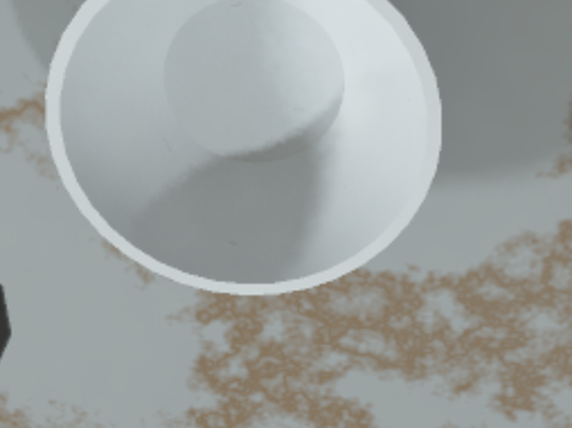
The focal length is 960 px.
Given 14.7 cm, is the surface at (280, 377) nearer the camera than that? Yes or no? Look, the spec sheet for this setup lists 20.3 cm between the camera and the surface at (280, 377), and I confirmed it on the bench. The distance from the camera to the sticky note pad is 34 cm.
No

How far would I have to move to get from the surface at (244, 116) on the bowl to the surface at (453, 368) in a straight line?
7.1 cm

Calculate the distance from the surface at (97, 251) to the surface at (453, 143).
7.2 cm

